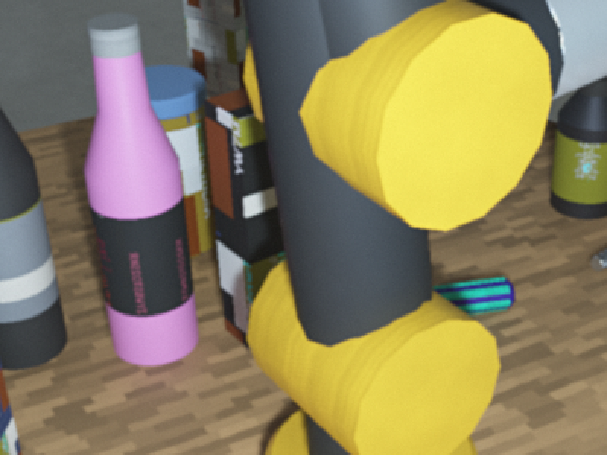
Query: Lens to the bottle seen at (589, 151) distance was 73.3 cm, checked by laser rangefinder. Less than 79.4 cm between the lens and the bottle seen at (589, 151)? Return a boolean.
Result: True
